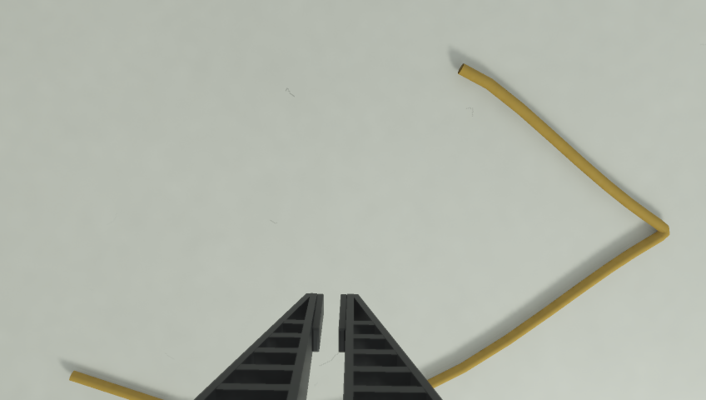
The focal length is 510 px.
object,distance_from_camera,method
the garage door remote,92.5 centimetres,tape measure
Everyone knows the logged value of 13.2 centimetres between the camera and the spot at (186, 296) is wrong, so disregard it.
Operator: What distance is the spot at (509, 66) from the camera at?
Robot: About 21.3 centimetres
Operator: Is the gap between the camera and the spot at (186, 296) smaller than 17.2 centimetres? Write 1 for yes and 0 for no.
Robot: 0
